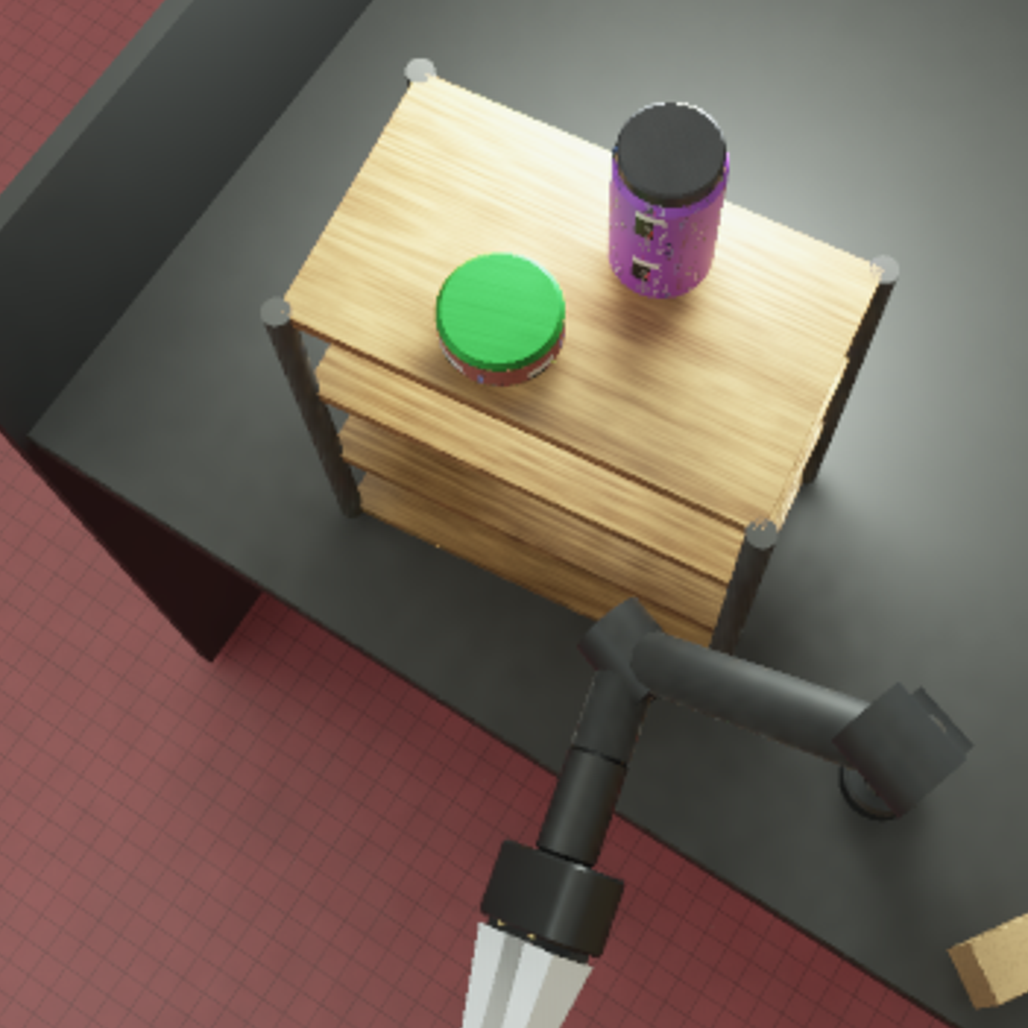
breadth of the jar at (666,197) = 0.069 meters
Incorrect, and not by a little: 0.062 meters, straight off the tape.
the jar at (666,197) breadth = 0.062 meters
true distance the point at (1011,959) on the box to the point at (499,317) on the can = 0.587 meters
